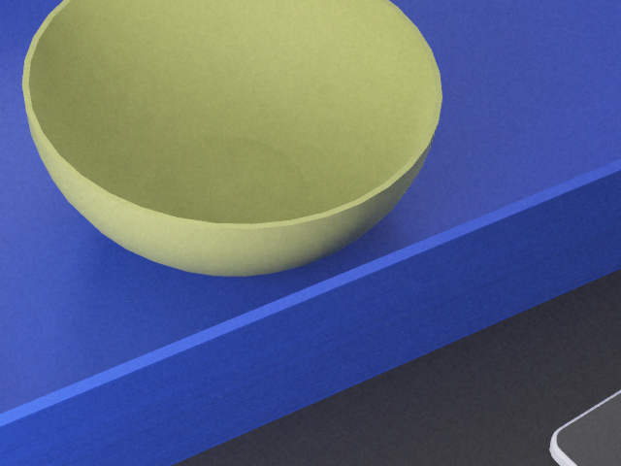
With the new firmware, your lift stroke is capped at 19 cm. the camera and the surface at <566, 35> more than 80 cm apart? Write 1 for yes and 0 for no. 1
